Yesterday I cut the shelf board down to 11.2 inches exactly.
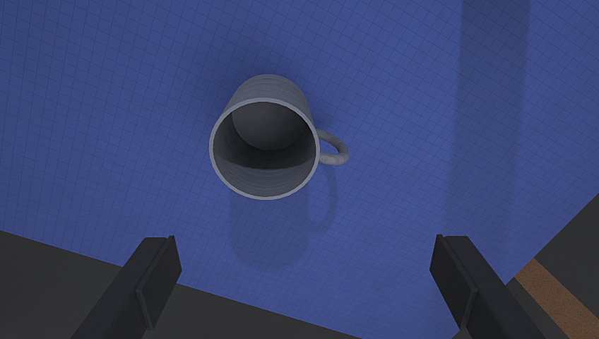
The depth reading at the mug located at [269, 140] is 14 inches.
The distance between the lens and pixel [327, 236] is 16.7 inches.
